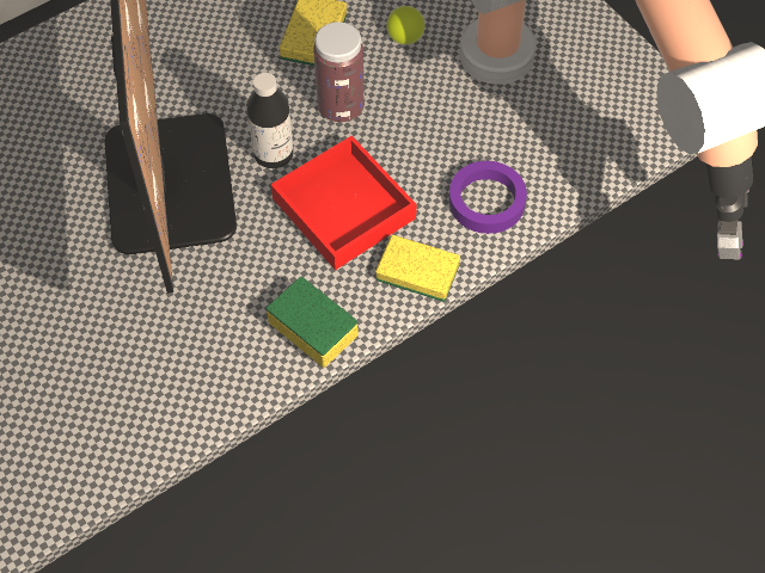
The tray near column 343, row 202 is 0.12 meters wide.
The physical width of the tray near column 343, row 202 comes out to 0.12 meters.
